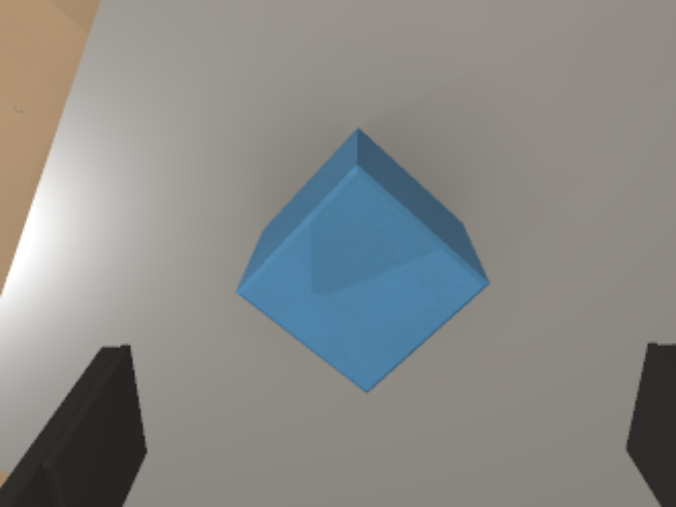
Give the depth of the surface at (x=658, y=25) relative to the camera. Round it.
14 centimetres
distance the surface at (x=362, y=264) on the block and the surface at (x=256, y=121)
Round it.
6 centimetres
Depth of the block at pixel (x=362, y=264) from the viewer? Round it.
13 centimetres
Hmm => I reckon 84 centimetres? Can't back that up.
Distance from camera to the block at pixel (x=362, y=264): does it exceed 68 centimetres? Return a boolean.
False
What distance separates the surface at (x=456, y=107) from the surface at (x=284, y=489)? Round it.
15 centimetres
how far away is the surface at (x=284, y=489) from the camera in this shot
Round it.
21 centimetres
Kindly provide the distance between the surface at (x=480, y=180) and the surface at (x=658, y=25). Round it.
6 centimetres
